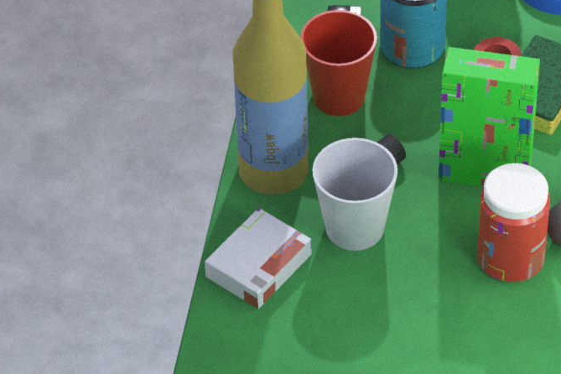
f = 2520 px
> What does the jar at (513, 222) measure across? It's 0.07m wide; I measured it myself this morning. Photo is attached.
0.07m wide.
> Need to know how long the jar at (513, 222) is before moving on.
0.13m end to end.
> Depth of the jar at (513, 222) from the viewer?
It's 2.55m away.
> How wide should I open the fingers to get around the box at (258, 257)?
0.1m wide.
